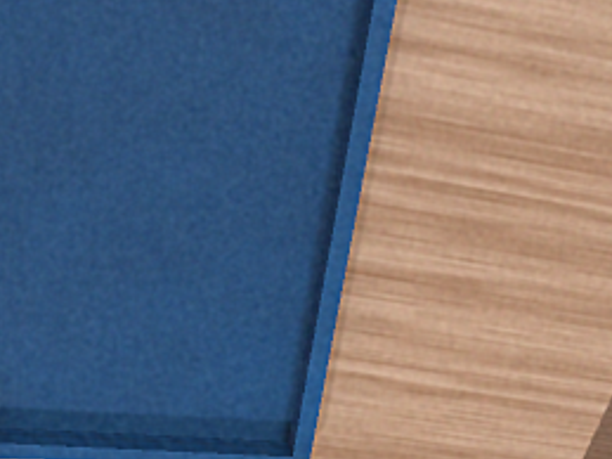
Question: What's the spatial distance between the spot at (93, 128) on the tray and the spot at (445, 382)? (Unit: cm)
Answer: Somewhere around 14.2 centimeters.

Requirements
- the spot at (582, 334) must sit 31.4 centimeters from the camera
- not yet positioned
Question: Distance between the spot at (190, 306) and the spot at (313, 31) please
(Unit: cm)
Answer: That's roughly 8.8 centimeters.

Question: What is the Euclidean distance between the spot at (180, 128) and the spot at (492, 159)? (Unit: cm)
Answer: ~9.2 centimeters

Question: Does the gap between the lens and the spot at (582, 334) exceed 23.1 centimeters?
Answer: yes

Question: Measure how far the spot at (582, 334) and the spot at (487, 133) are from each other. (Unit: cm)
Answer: Just about 7.8 centimeters.

